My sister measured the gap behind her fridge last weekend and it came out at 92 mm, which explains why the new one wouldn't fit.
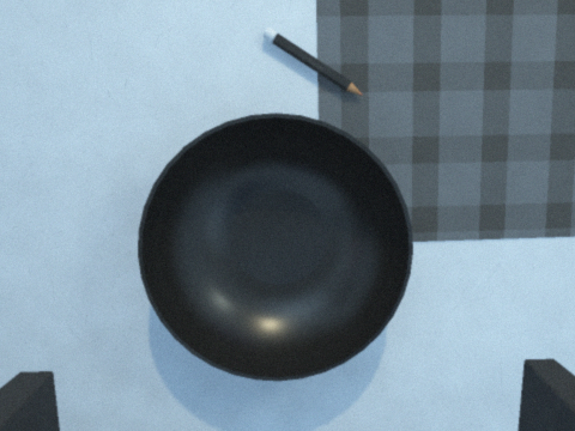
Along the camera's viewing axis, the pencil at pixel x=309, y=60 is 376 mm out.
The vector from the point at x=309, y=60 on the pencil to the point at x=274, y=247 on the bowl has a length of 149 mm.
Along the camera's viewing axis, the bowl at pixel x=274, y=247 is 404 mm out.
